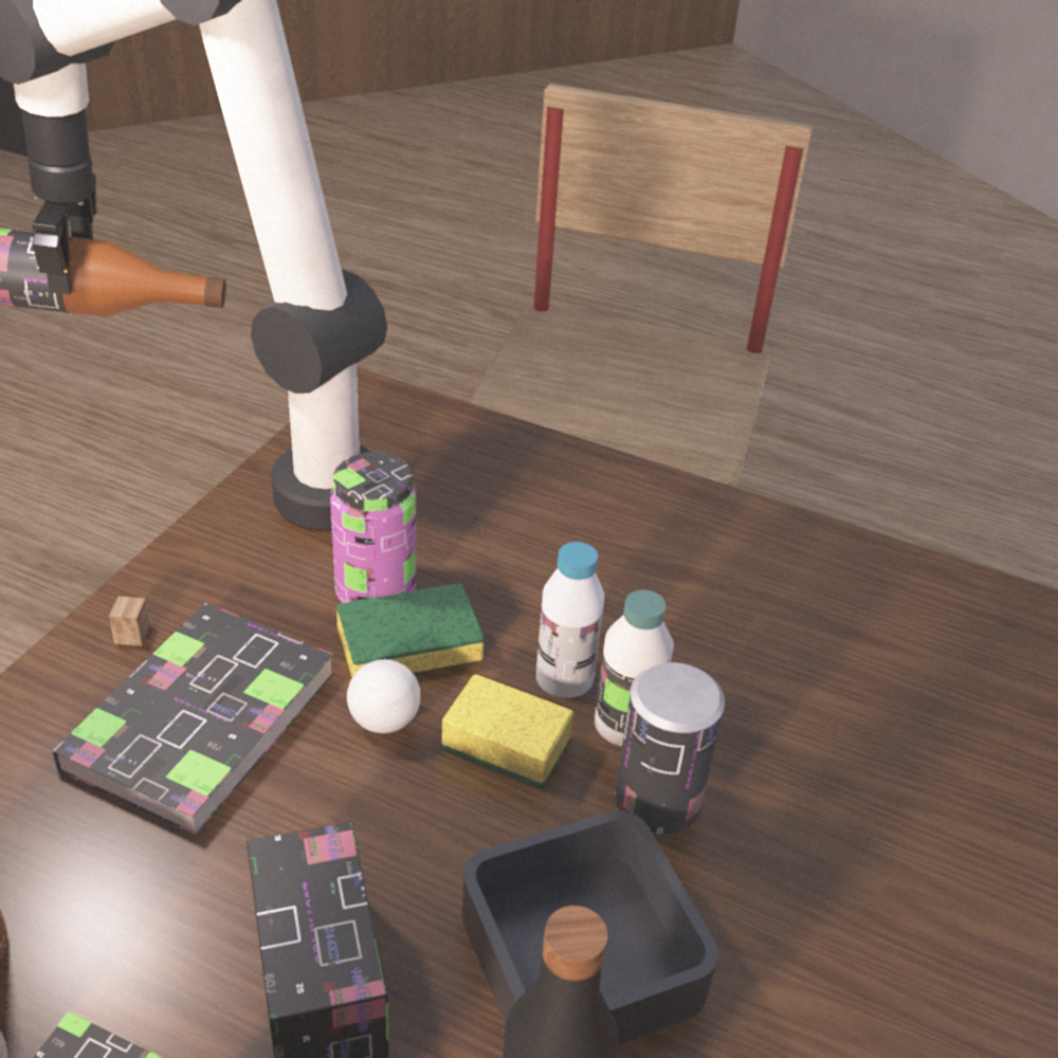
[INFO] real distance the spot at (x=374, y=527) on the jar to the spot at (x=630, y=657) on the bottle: 10 inches
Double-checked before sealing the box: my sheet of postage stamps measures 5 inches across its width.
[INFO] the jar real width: 3 inches
